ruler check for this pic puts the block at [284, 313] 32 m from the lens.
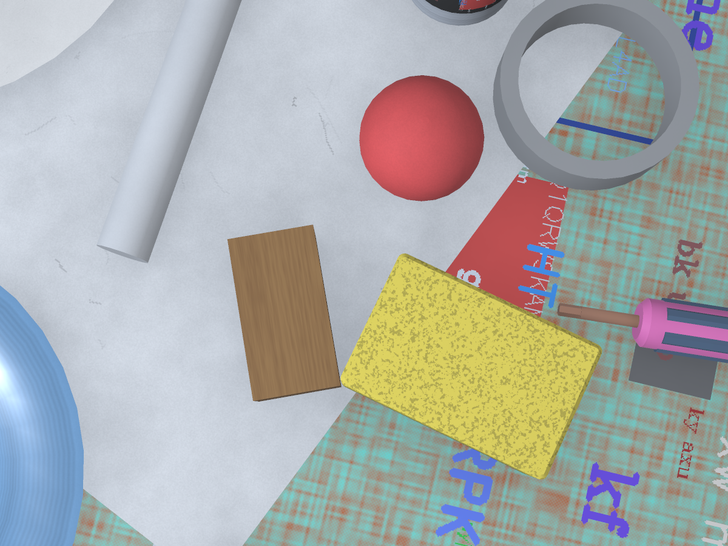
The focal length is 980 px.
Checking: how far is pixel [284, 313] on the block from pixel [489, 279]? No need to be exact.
About 0.1 m.
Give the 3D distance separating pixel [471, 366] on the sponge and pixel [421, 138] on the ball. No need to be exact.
roughly 0.1 m
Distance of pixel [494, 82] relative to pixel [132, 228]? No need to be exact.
My estimate is 0.19 m.
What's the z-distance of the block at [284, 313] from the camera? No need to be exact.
I think there's been a mix-up: it looks like 0.44 m, not 32 m.
